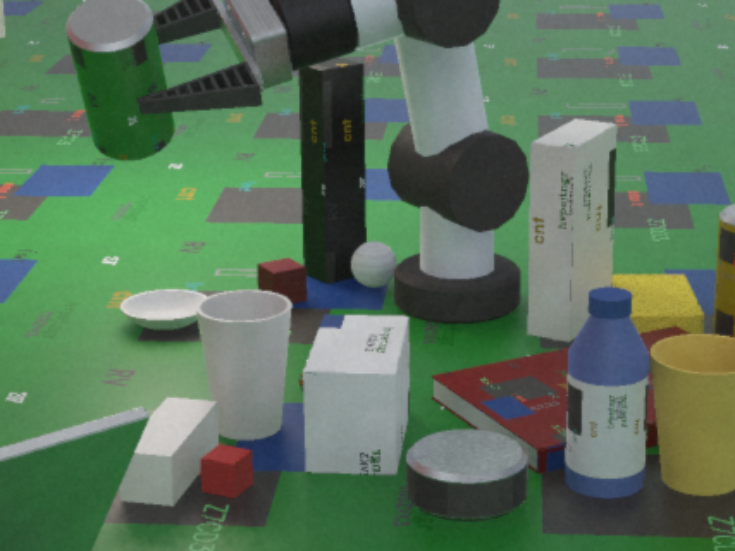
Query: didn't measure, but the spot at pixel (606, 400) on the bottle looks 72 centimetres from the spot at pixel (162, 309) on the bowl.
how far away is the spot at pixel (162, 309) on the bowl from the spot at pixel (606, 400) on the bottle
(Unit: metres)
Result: roughly 0.53 m
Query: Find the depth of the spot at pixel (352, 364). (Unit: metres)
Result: roughly 1.32 m
